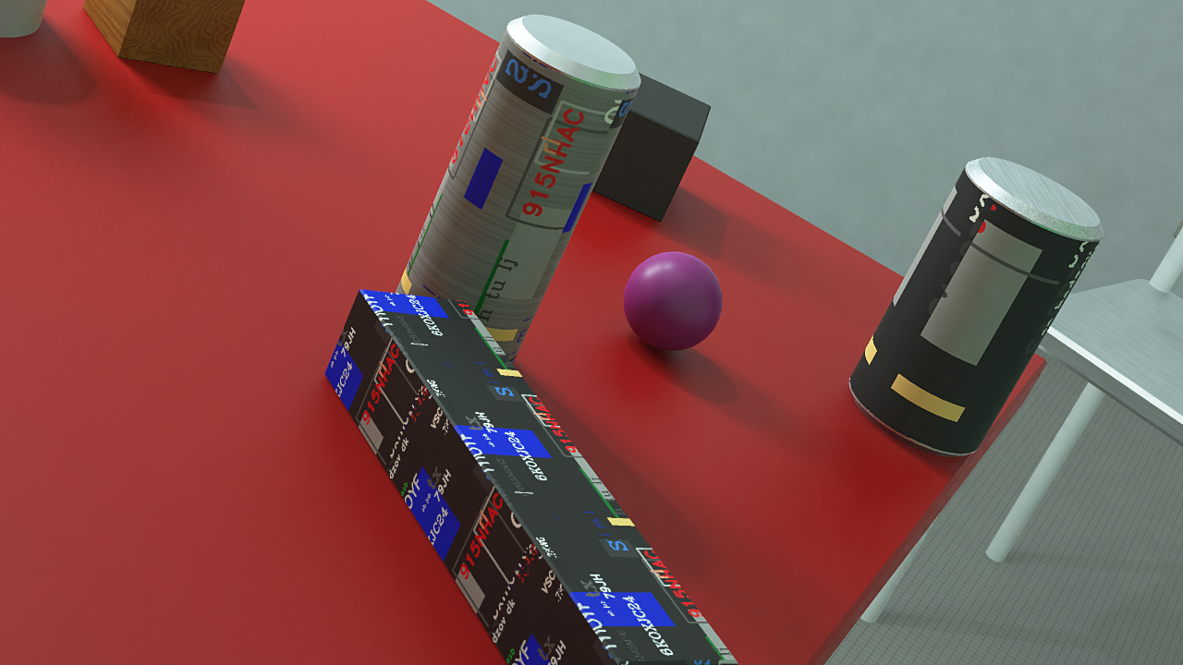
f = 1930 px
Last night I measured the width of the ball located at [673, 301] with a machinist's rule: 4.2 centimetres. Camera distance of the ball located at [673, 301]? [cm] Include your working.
Actual size: about 4.2 cm (your figure)
Endpoints: (629, 279), (716, 322)
Size in pixels = sqrt((716 - 629)^2 + (322 - 279)^2) = 97 px
Distance from the camera = focal length * actual size / size in pixels = 1930 * 4.2 / 97 = 83.6 cm
